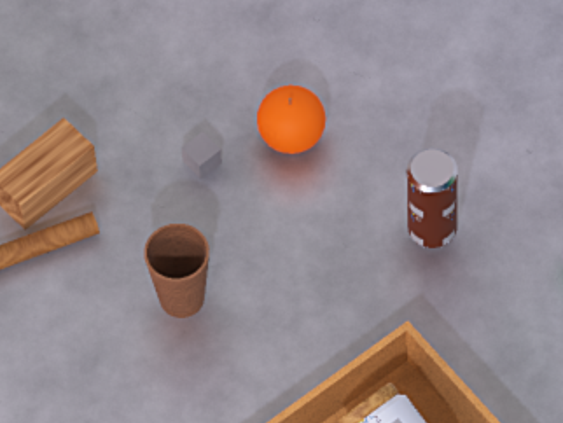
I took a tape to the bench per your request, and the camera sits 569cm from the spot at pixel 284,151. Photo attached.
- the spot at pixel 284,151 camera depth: 569cm.
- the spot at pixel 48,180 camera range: 564cm.
